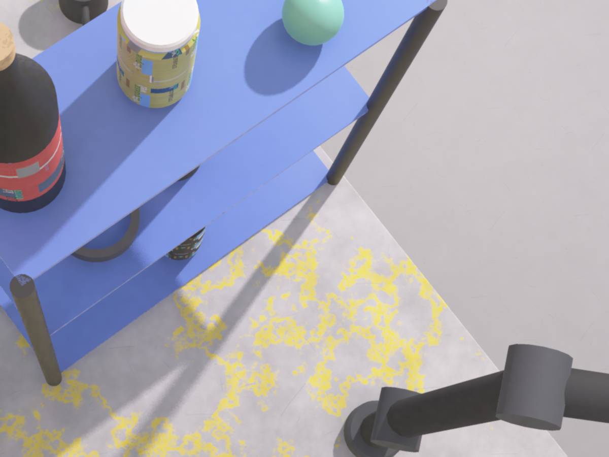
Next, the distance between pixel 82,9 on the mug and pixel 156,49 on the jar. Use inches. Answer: About 30 in.
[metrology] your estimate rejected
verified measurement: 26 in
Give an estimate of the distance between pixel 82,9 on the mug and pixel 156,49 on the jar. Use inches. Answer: 26 in.
